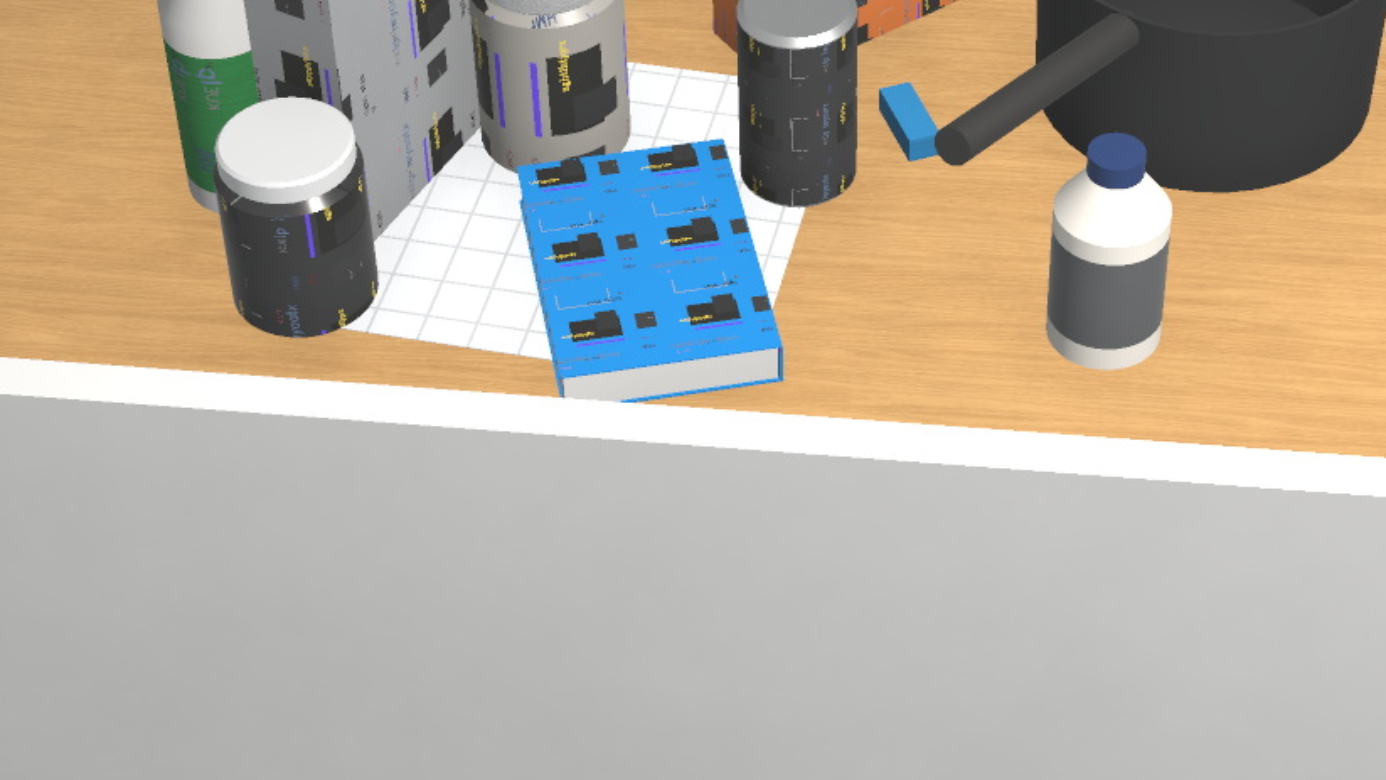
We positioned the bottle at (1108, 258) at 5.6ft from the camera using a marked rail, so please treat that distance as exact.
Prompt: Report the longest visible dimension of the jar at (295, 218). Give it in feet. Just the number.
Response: 0.4

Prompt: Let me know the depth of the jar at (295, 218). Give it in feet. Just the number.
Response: 5.7

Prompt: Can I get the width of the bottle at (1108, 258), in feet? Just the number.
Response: 0.2

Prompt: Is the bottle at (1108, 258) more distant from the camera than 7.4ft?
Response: No

